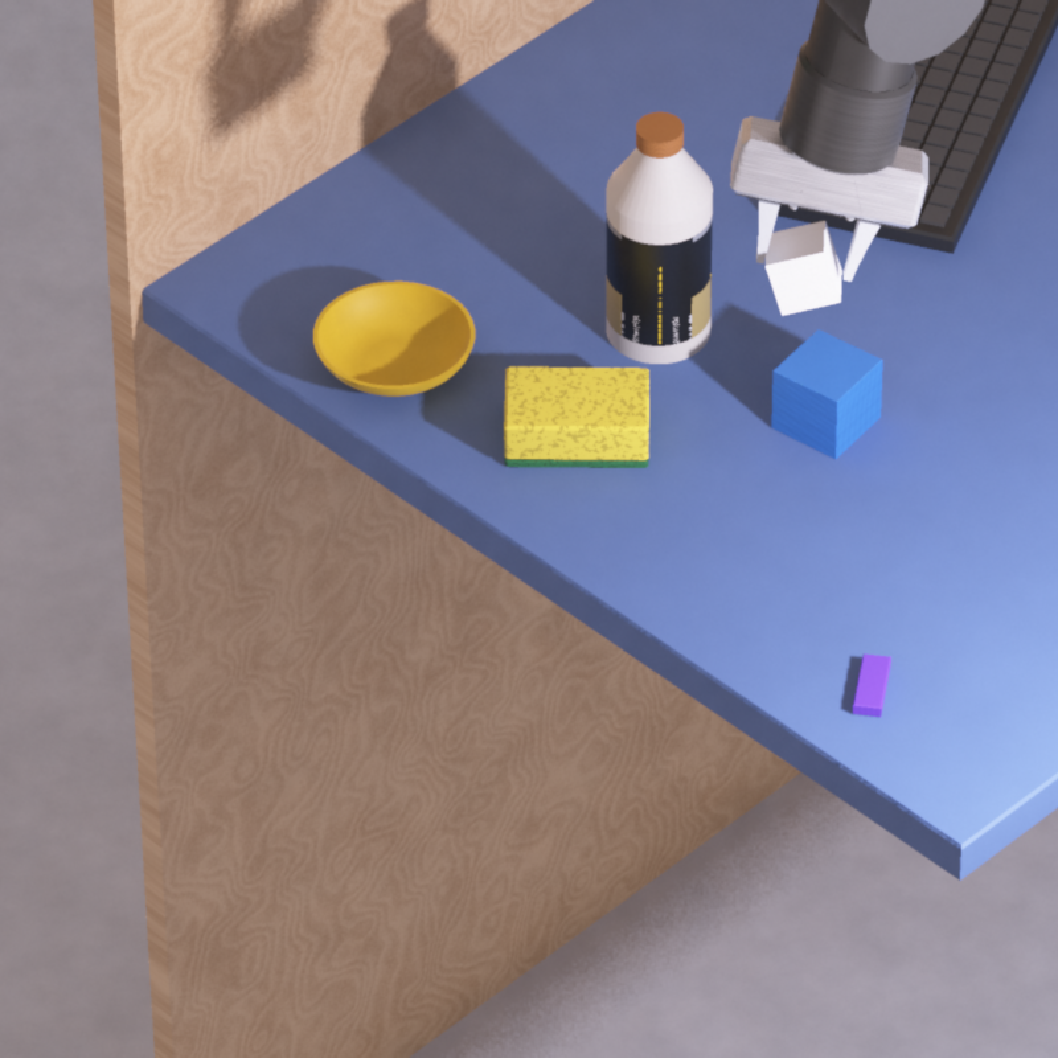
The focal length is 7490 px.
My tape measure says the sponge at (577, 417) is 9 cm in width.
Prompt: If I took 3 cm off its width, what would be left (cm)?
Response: 6 cm.

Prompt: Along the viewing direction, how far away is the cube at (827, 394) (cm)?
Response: ~467 cm.

